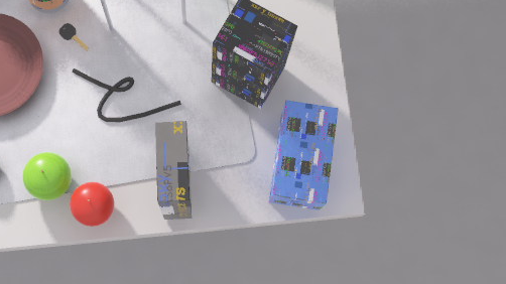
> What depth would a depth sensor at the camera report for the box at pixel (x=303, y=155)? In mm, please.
1100
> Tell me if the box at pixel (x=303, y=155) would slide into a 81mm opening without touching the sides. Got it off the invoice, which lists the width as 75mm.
Yep
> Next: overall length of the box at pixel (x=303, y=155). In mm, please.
139
